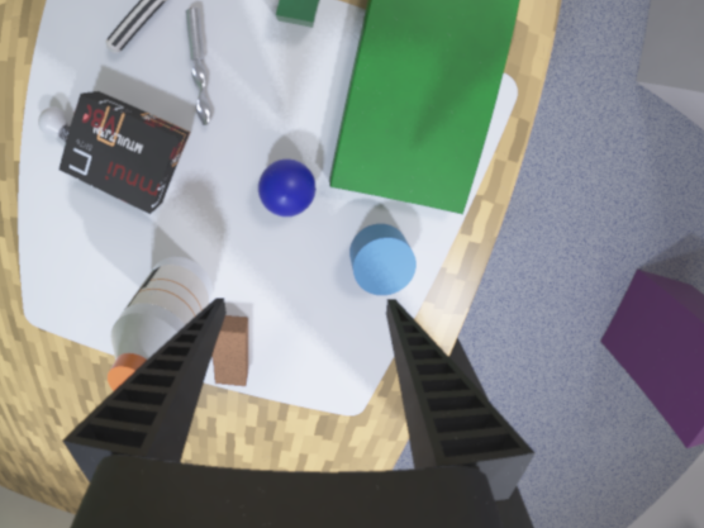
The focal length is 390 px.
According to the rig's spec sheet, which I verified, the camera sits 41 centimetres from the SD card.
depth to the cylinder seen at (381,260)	28.1 centimetres.
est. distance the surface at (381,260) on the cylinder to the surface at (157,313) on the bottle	15.7 centimetres.
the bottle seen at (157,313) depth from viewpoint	22.6 centimetres.
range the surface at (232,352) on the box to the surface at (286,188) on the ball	15.2 centimetres.
